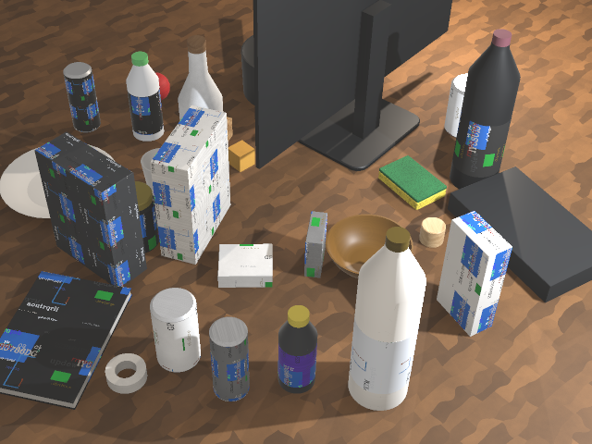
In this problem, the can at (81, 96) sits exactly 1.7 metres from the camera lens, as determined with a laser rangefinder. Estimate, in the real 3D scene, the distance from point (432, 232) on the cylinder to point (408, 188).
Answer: 0.13 metres
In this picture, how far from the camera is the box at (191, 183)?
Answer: 1.39 metres
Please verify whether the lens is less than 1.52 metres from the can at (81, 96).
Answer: no
